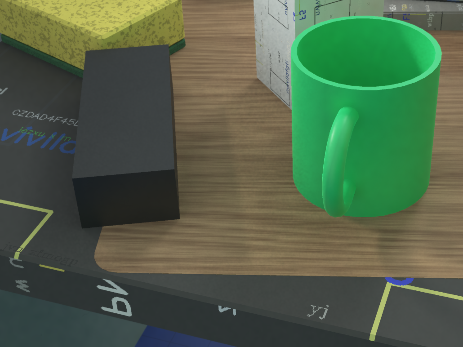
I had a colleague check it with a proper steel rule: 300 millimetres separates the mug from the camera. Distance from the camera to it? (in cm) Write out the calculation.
Depth = 30.0 cm (from the question)
Answer: 30.0 cm
